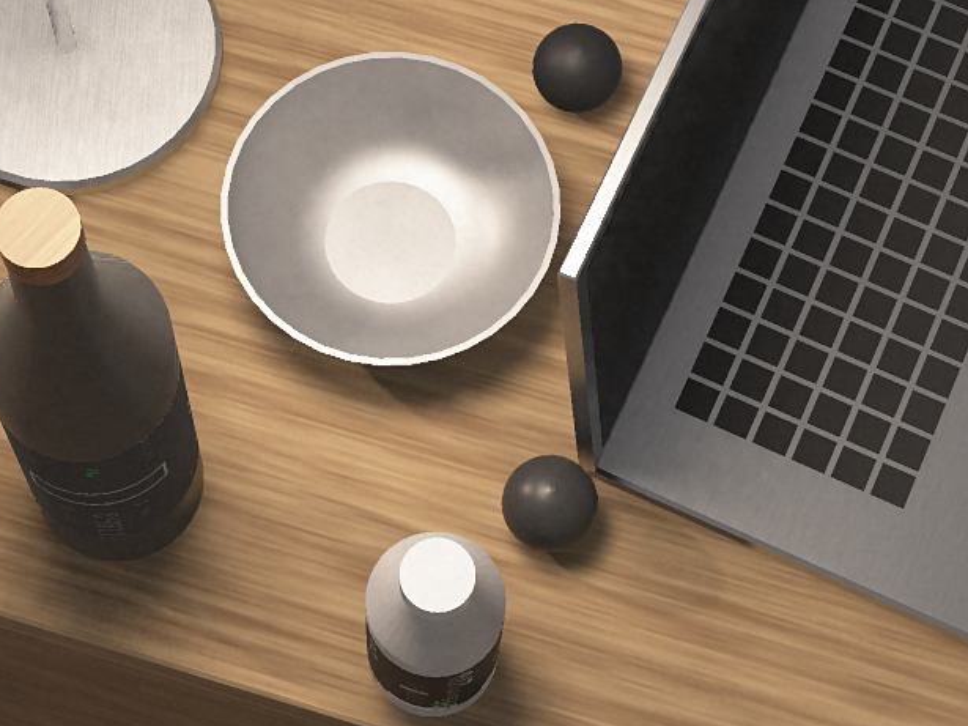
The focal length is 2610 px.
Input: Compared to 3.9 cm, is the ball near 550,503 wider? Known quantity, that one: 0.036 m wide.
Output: no
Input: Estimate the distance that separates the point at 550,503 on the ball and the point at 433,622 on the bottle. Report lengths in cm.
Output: Straight line: 9.9 cm.
